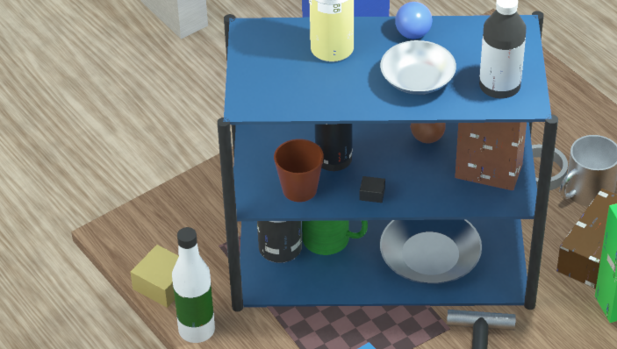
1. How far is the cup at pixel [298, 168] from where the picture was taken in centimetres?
268 centimeters
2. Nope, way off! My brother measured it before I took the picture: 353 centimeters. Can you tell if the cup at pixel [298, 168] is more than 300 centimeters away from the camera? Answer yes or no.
yes
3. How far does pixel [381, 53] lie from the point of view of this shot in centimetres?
340 centimeters
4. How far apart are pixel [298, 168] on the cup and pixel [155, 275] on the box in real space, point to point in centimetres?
41 centimeters
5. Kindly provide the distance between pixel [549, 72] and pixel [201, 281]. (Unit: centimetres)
118 centimeters
